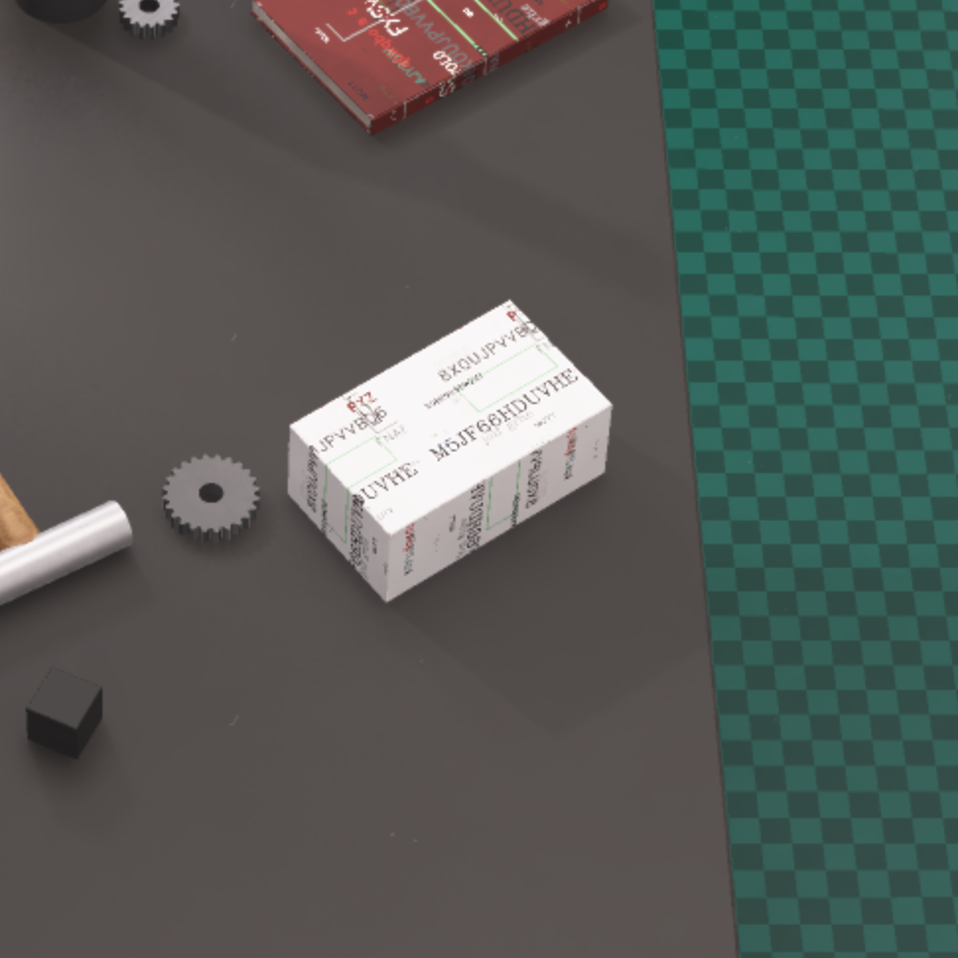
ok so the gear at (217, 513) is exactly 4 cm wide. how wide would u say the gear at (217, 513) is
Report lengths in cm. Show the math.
True size = 4.0 cm (as stated)
No estimate is needed, so the answer is 4.0 cm.
